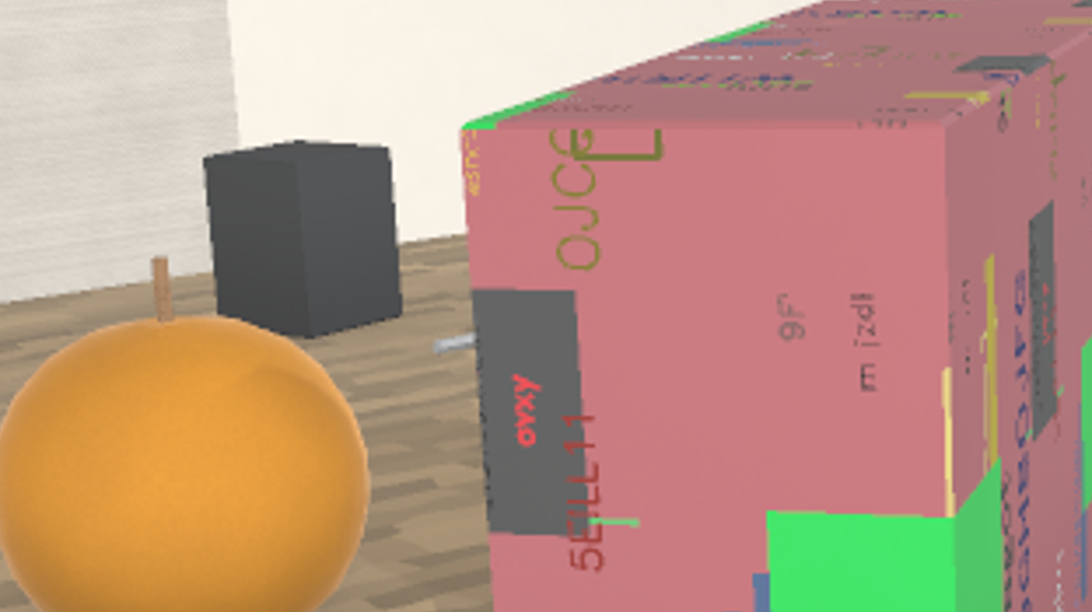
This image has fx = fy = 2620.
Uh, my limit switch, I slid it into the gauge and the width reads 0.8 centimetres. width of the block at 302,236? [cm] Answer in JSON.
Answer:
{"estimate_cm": 4.7}
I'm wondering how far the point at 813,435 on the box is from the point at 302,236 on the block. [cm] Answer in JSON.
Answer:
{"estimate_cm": 38.9}
